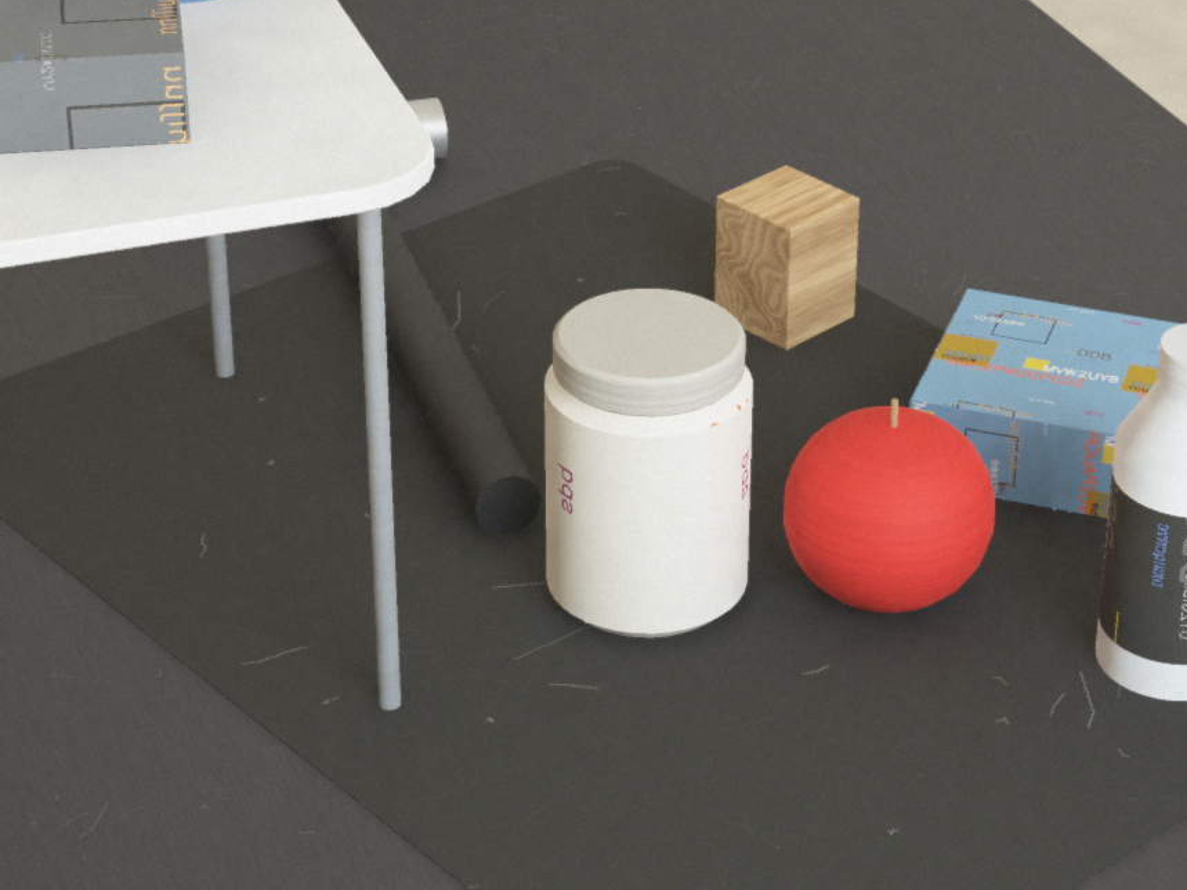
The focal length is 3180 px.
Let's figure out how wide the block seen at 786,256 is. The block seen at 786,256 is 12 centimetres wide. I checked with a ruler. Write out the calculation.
Real size ≈ 12.0 cm, as given
No estimate is needed, so the answer is 12.0 cm.
